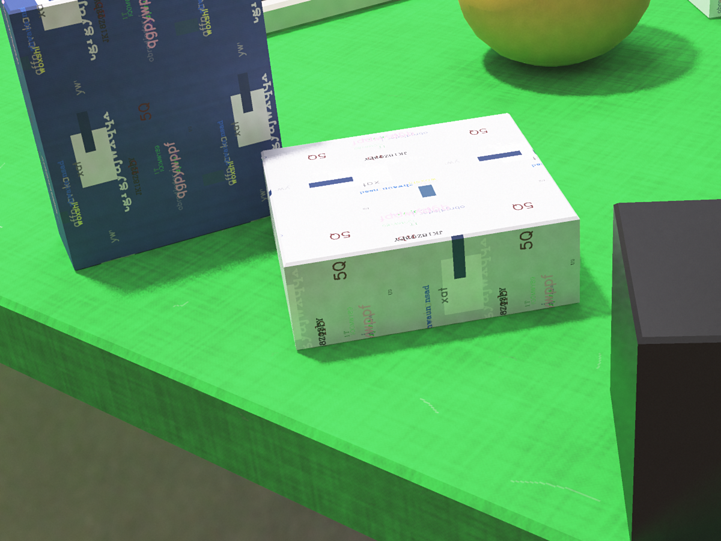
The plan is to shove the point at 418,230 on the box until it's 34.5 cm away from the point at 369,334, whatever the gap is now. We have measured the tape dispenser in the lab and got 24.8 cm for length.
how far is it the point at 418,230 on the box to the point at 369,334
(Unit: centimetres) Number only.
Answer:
3.2
